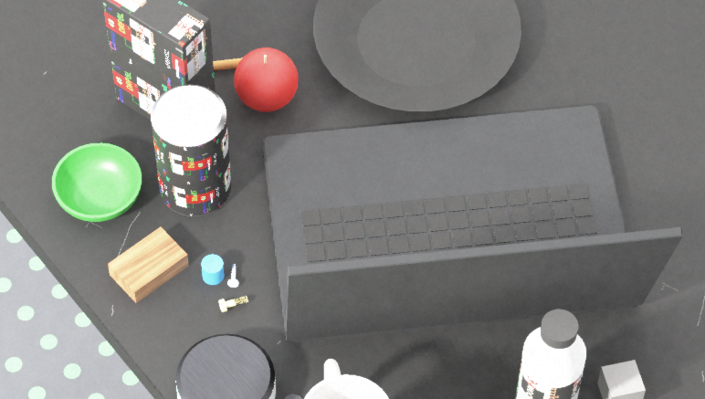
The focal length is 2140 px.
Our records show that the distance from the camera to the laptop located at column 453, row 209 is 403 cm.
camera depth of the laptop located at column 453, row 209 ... 403 cm
